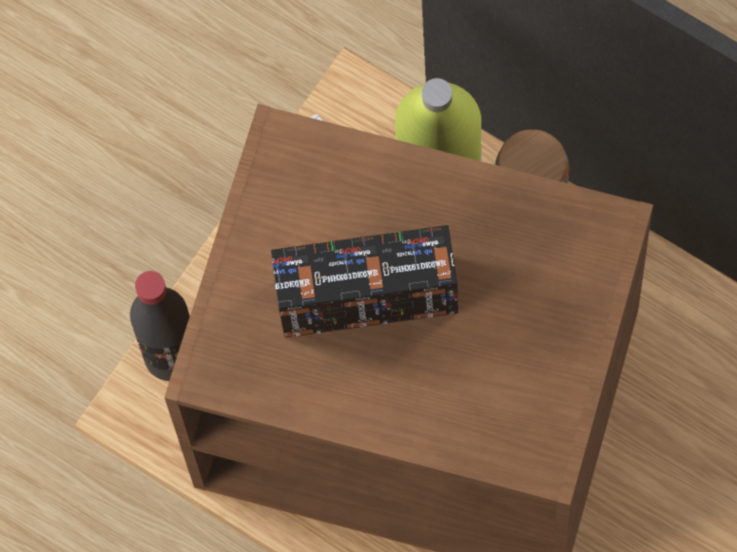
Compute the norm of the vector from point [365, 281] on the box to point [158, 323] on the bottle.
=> about 0.34 m
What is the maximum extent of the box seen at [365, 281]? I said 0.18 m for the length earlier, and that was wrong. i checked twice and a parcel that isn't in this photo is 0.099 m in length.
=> about 0.17 m
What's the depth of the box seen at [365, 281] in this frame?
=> about 3.06 m
